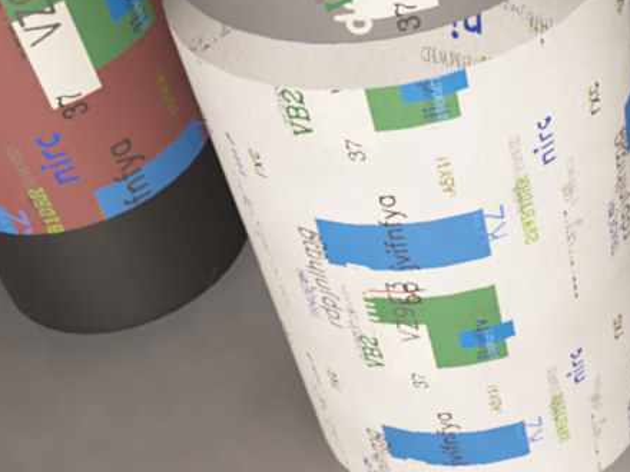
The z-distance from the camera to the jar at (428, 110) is 203 millimetres.
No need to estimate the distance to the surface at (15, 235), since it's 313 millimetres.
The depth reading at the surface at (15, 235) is 313 millimetres.
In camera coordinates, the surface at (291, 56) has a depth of 189 millimetres.
